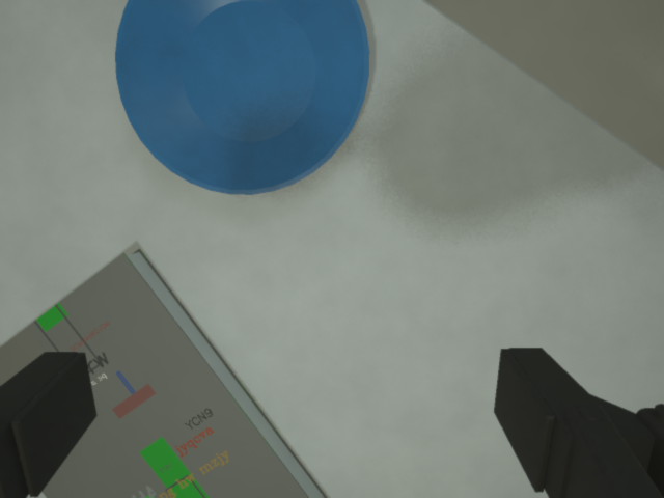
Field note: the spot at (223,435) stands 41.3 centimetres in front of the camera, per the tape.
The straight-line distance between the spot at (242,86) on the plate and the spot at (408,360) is 27.4 centimetres.
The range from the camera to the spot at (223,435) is 41.3 centimetres.
